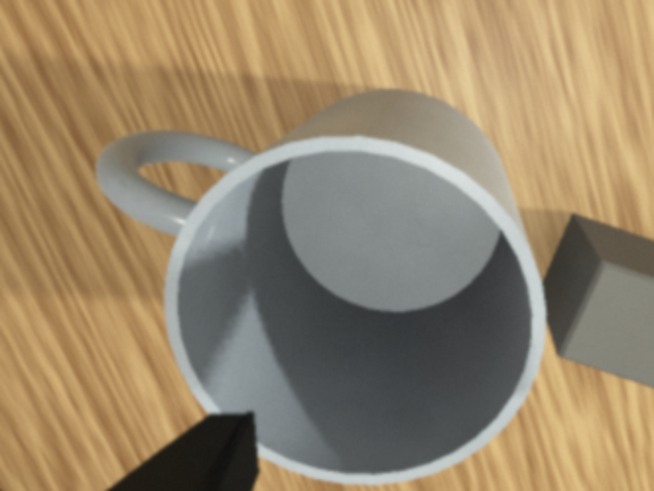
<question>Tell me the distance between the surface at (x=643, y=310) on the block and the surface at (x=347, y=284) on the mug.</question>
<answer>It's about 108 mm.</answer>
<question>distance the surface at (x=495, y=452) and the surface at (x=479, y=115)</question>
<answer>Around 141 mm, point to point.</answer>
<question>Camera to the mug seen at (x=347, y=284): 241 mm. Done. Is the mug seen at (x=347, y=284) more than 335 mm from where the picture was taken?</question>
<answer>no</answer>
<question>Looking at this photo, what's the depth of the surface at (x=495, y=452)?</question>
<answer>259 mm from the camera.</answer>
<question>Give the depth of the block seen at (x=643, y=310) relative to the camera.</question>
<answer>That's 174 mm.</answer>
